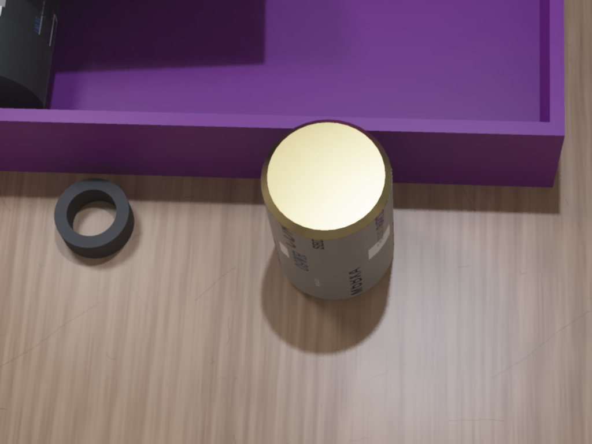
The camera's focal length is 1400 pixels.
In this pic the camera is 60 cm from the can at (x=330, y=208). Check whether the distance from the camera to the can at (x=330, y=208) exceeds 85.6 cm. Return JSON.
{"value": false}
